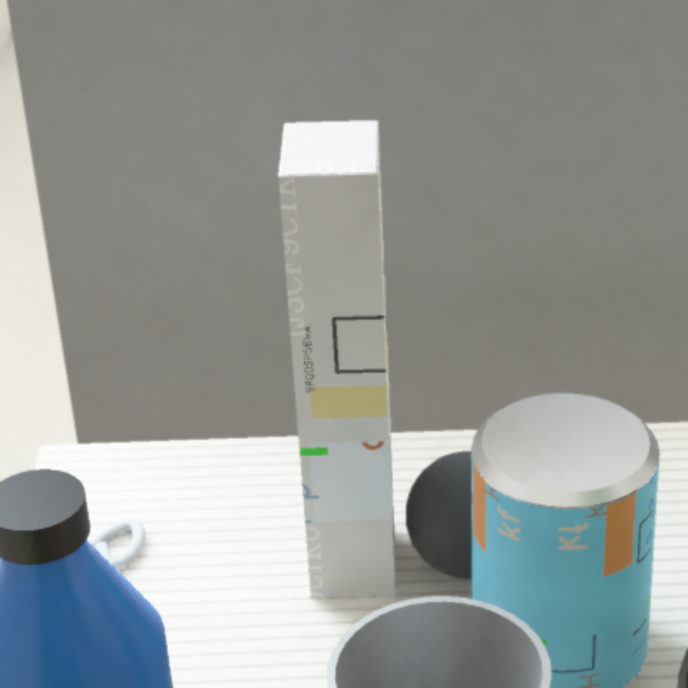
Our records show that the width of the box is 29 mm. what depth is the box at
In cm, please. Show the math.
Real size ≈ 2.9 cm, as given
Endpoints: (293, 361), (387, 358)
Size in pixels = sqrt((387 - 293)^2 + (361 - 358)^2) = 94 px
Focal length ≈ 1760 px
Depth = focal length * real size / size in pixels = 1760 * 2.9 / 94 = 54.3 cm
